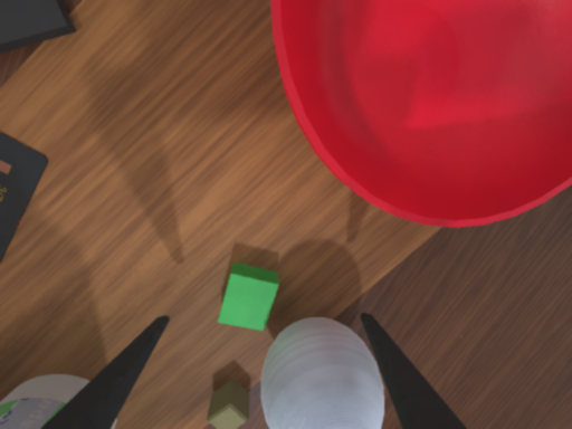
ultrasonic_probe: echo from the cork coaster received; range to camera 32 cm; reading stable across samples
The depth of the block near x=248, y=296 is 13 cm.
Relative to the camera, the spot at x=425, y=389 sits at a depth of 8 cm.
